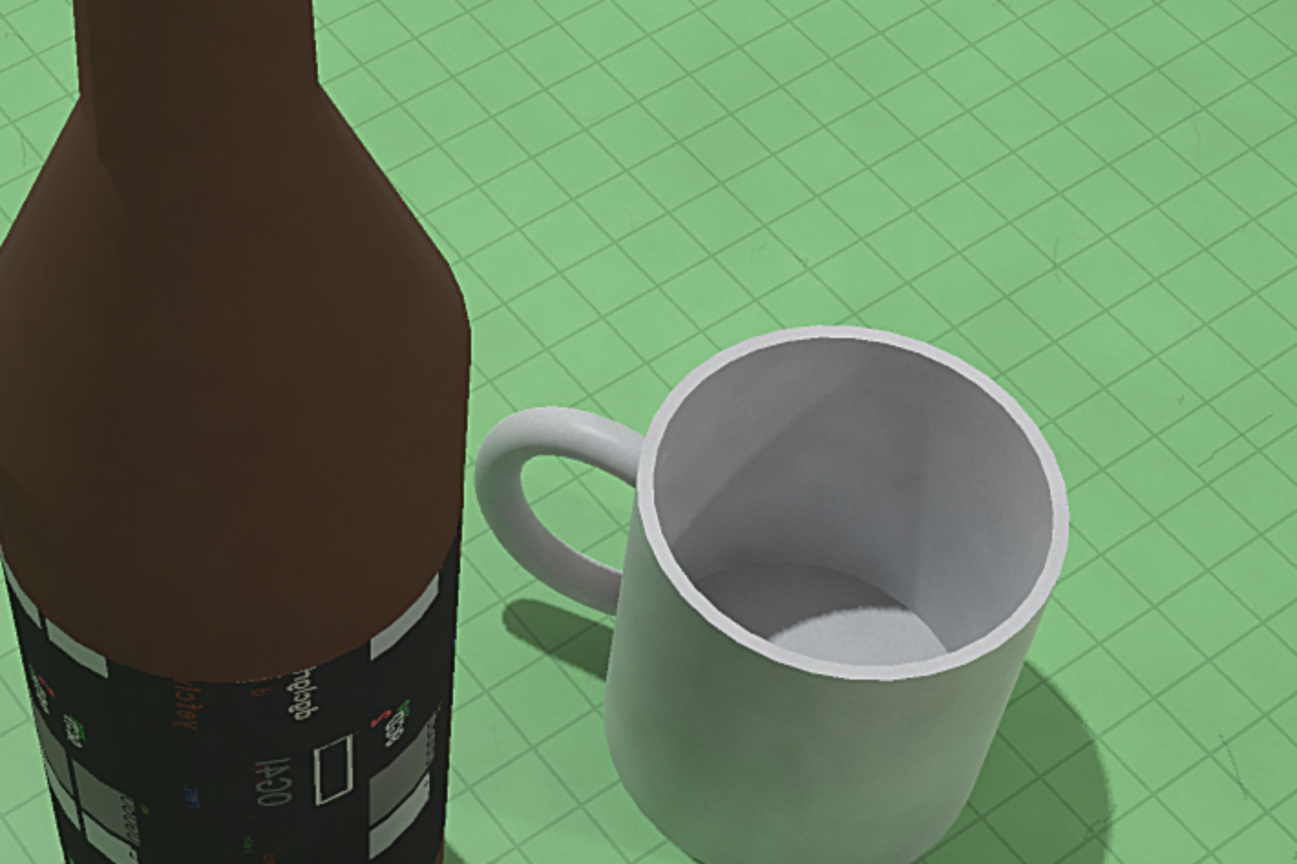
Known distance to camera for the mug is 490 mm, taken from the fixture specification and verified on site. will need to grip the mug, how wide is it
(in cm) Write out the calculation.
Depth ≈ 49.0 cm, as given
Endpoints: (606, 693), (1054, 459)
Size in pixels = √((1054 − 606)² + (693 − 459)²) = 505 px
Focal length ≈ 2590 px
Actual size = depth × size in pixels ÷ focal length = 49.0 × 505 ÷ 2590 = 9.6 cm
